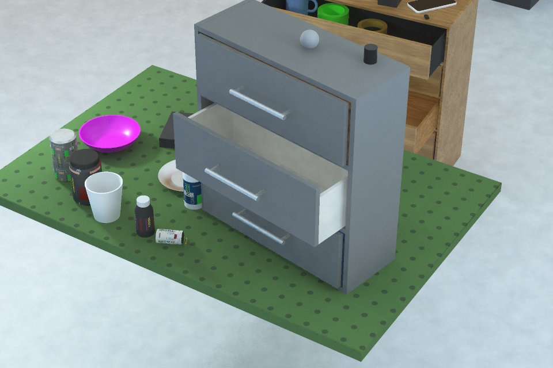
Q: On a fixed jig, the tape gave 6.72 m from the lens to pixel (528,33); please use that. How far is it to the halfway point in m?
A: 3.36 m
